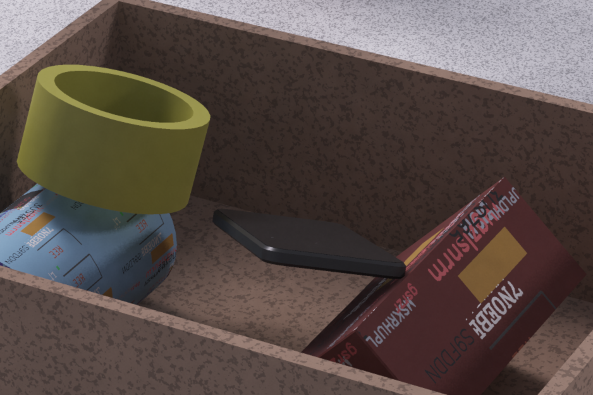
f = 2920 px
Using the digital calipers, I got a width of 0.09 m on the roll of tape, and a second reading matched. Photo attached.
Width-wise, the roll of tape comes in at 0.09 m.
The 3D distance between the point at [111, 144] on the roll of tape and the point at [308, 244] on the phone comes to 0.12 m.
